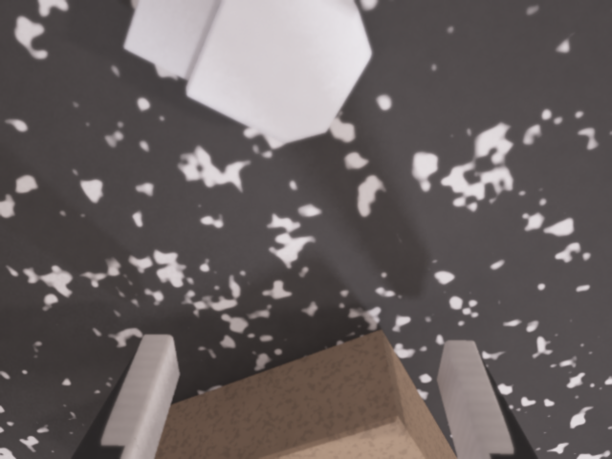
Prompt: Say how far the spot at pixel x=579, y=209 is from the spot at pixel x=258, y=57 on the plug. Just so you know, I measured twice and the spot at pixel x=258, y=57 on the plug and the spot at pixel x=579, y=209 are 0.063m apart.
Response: 0.063m.

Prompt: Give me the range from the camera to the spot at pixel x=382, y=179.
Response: 0.084m.

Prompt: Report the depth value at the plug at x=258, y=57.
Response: 0.063m.

